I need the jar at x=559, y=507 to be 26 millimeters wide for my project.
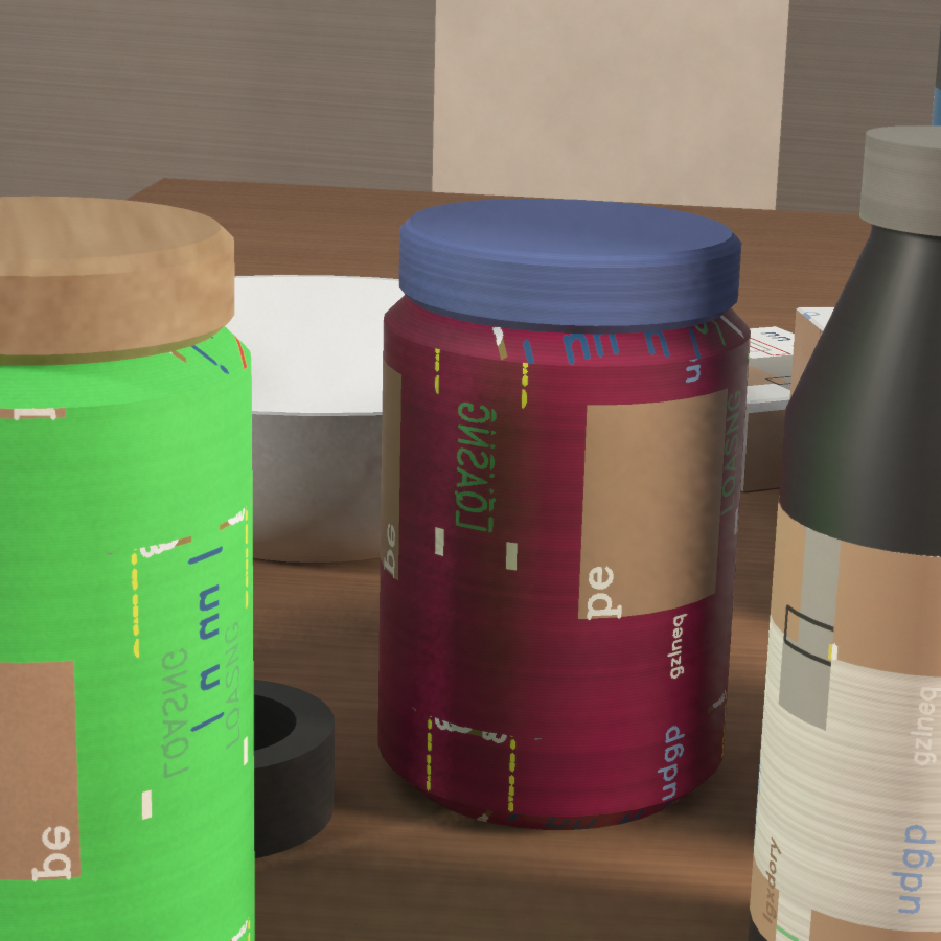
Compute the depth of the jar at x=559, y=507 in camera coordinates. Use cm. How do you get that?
Real span: about 7.2 cm
Edge pixels: (380, 512), (738, 516)
Apparent span = sqrt((738 - 380)^2 + (516 - 512)^2) = 358 px
Focal length: about 2060 px
Distance = focal length * real span / apparent span = 2060 * 7.2 / 358 = 41.4 cm
